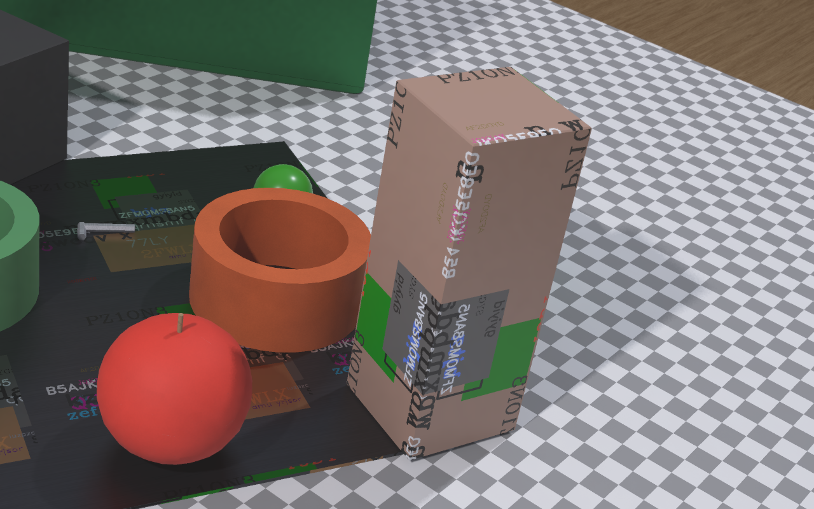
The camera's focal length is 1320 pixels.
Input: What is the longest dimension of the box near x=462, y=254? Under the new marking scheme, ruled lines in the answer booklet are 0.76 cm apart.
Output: 20.4 cm end to end.
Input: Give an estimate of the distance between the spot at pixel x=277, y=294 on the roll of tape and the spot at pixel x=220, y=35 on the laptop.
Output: I'd say 35.9 cm.
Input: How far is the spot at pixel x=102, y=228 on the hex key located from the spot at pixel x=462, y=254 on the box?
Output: It's about 29.7 cm.
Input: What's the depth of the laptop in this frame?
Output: Estimated at 103 cm.
